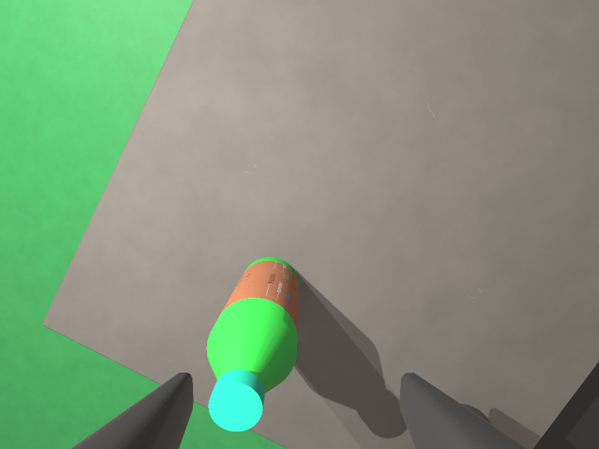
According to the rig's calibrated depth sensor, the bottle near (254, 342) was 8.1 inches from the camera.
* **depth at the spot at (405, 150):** 13 inches
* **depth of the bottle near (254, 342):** 8.1 inches
